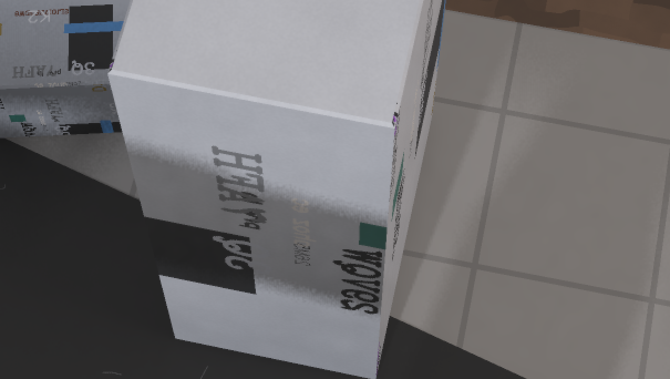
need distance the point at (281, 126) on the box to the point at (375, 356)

14.1 cm

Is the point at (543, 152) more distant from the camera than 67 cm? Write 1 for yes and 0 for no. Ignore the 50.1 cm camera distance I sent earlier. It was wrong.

0

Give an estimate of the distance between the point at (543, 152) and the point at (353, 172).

17.7 cm

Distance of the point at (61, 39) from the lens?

51.7 cm

